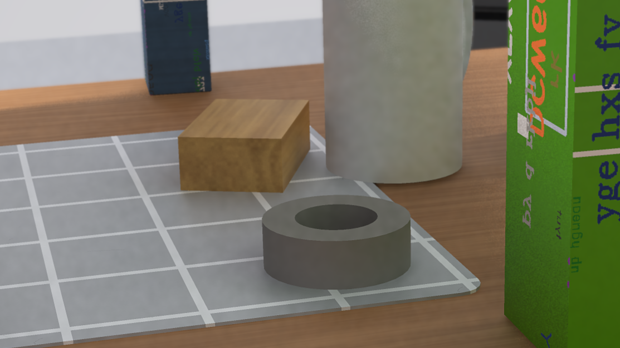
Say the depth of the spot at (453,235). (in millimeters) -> 571
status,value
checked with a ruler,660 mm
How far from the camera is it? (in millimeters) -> 660
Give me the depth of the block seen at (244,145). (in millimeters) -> 724
